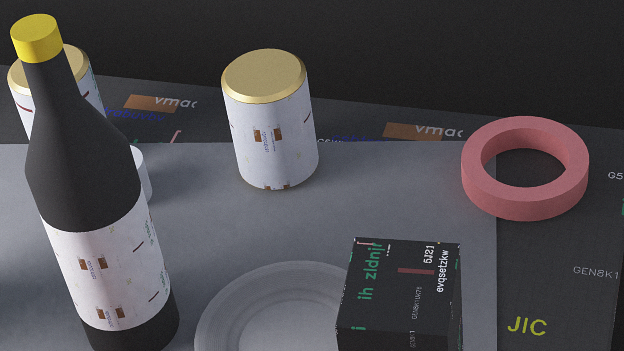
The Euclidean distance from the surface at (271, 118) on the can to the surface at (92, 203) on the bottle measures 22.6cm.
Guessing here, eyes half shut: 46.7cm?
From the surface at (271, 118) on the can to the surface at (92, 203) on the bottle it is 22.6cm.
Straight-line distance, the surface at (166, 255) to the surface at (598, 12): 58.6cm.
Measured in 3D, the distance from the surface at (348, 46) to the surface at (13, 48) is 49cm.
